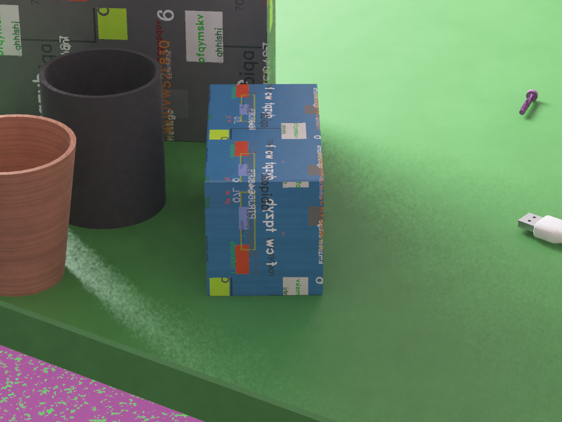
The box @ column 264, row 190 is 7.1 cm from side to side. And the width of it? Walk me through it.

Physical size = 7.1 cm (from the question)
Answer: 7.1 cm
